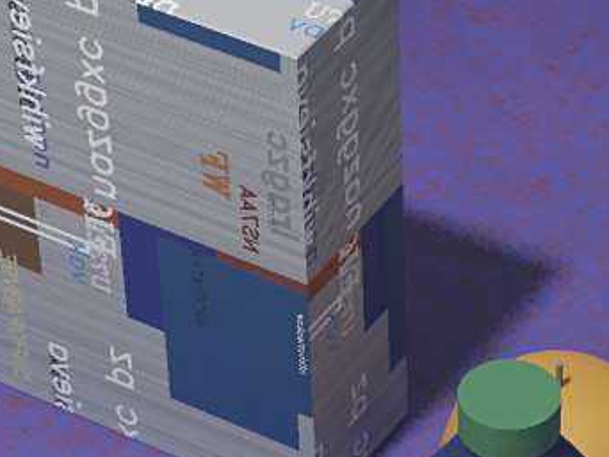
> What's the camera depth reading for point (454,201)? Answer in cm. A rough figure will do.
126
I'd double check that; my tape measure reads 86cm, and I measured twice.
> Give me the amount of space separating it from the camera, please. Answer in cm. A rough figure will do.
86
